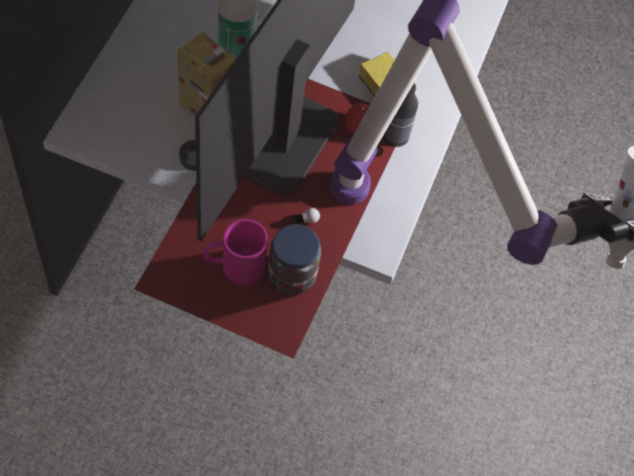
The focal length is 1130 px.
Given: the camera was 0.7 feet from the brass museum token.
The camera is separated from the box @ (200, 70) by 6.7 feet.
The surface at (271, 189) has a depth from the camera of 7 feet.
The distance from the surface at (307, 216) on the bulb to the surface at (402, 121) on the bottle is 0.8 feet.
